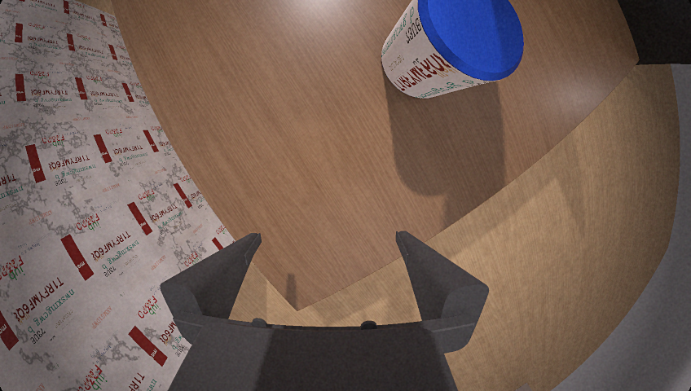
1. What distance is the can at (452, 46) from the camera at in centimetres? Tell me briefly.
I'd estimate 10.2 centimeters.
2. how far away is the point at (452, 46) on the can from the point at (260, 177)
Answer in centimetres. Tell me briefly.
They're about 19.3 centimeters apart.
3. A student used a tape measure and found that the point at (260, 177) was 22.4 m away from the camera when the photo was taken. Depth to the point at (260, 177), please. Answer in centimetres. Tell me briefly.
About 22.4 centimeters, going by the photo. Is 22.4 m a typo?
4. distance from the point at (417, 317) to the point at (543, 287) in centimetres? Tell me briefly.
93.3 centimeters or so.
